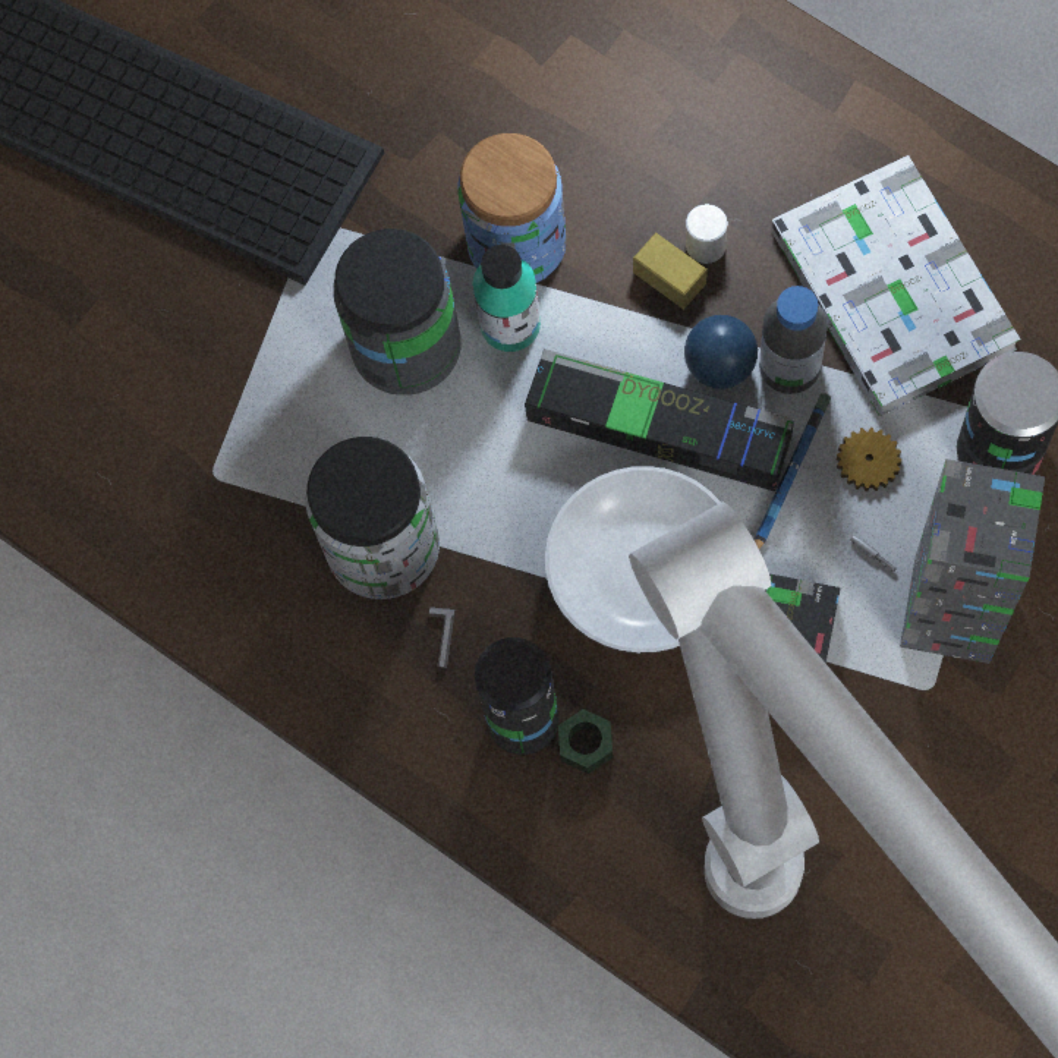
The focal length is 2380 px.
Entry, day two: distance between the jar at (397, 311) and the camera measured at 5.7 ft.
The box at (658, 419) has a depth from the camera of 5.9 ft.
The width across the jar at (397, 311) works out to 0.3 ft.
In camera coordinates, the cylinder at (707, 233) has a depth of 6.1 ft.
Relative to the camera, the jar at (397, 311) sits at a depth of 5.7 ft.
